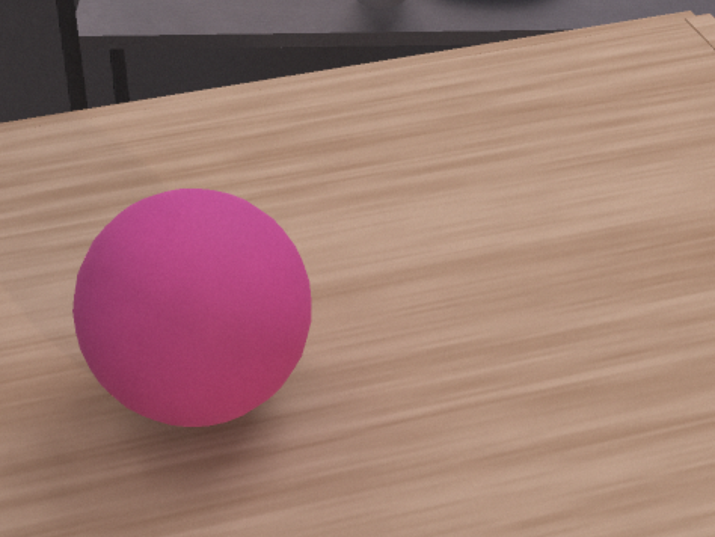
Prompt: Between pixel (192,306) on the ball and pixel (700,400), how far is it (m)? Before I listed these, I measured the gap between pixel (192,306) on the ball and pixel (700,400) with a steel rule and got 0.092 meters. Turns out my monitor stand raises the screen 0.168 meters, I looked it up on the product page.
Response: 0.092 meters

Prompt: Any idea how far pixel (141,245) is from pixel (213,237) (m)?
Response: about 0.011 meters

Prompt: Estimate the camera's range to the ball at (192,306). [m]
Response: about 0.243 meters

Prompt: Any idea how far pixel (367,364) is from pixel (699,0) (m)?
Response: about 1.581 meters

